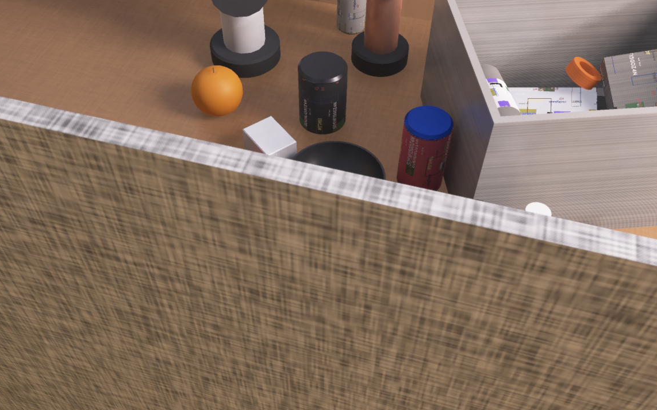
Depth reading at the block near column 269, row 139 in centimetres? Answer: 96.9
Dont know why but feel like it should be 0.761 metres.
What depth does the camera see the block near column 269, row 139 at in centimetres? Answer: 96.9
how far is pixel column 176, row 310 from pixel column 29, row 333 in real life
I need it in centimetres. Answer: 25.7
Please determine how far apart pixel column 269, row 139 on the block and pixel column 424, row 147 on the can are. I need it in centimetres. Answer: 23.2
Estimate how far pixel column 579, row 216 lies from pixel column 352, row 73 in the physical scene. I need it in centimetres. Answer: 45.3
